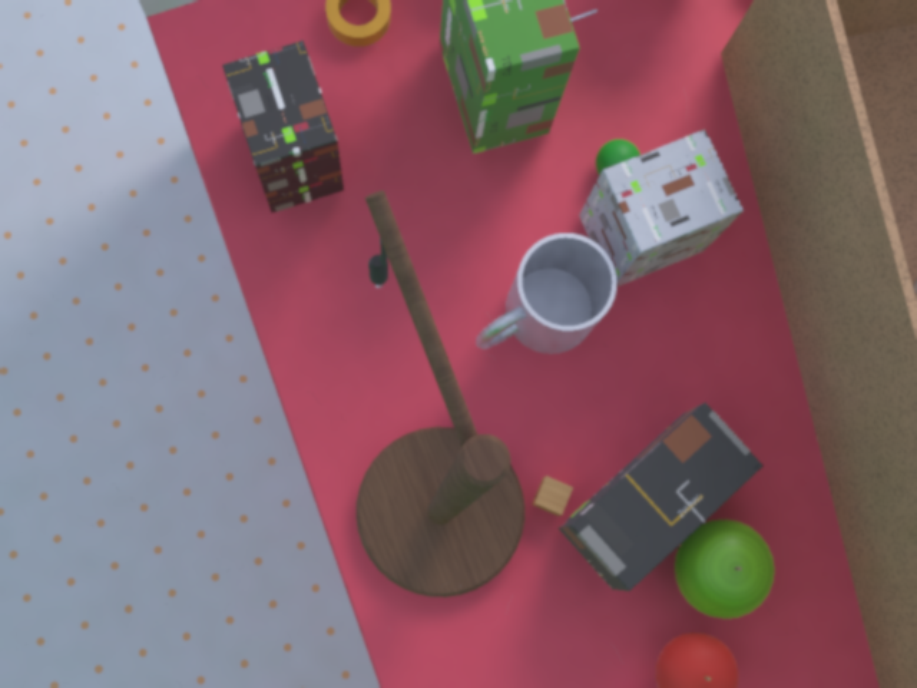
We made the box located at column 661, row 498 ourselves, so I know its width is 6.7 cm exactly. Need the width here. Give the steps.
True span ≈ 6.7 cm (from the question)
No estimate is needed, so the answer is 6.7 cm.
